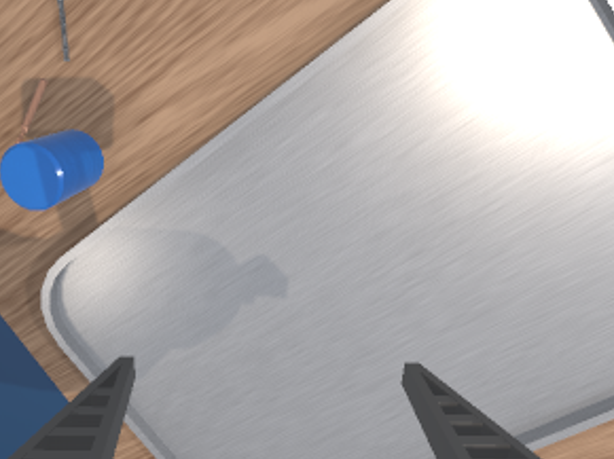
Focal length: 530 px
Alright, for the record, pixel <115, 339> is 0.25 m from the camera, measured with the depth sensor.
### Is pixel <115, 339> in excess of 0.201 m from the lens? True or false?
true

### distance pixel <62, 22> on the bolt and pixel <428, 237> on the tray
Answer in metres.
0.175 m

